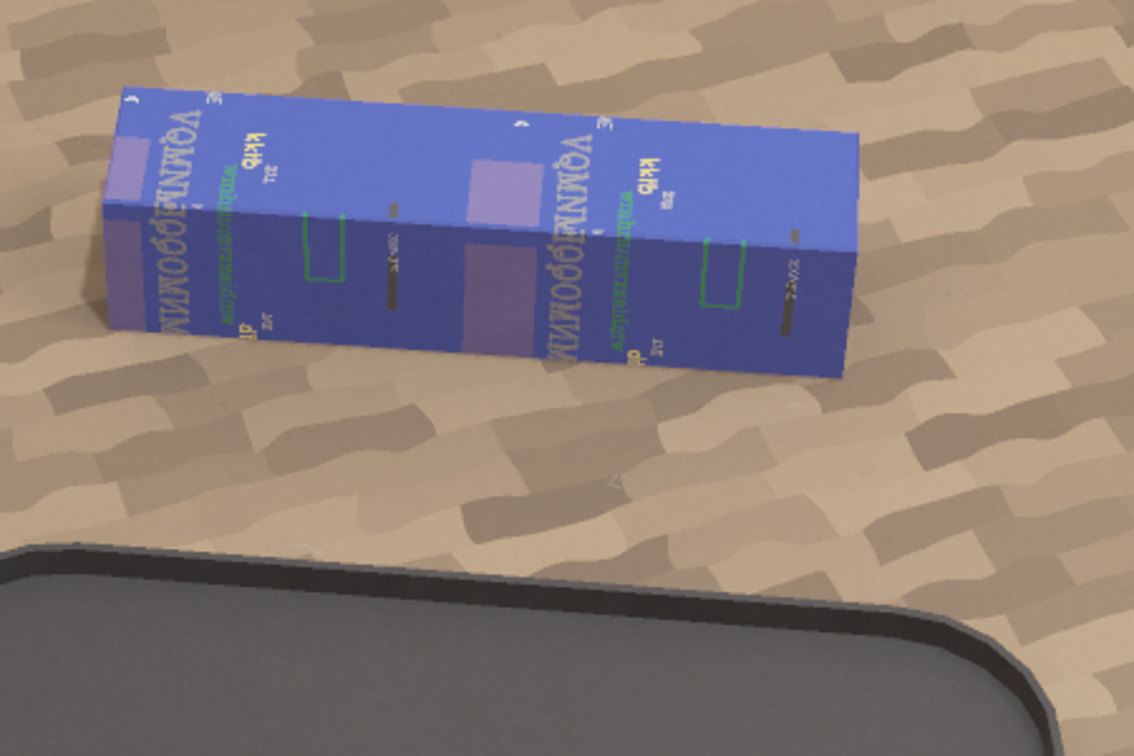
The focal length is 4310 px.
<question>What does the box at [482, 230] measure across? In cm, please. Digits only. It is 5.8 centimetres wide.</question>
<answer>5.8</answer>
